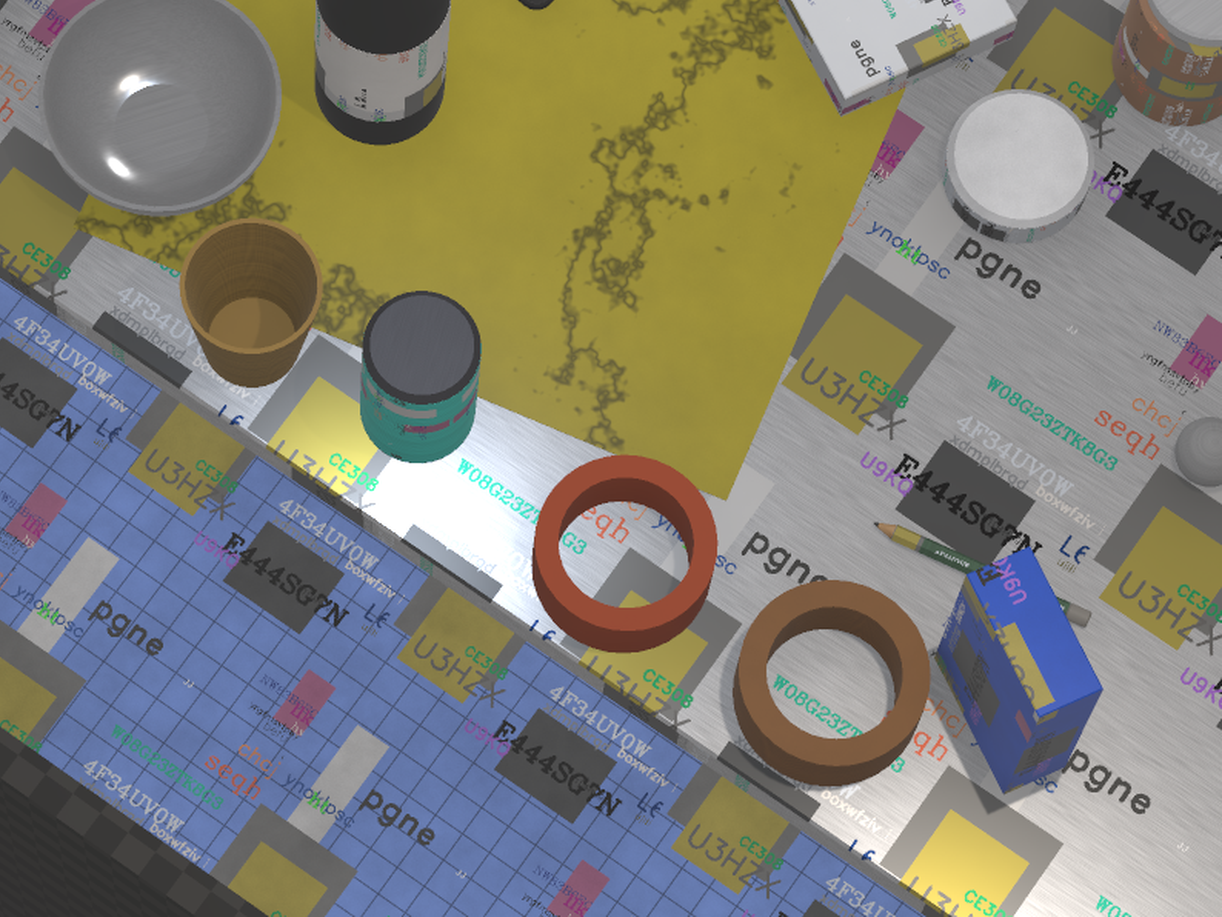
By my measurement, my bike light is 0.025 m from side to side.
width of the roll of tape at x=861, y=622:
0.11 m
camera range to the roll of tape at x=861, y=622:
3.49 m
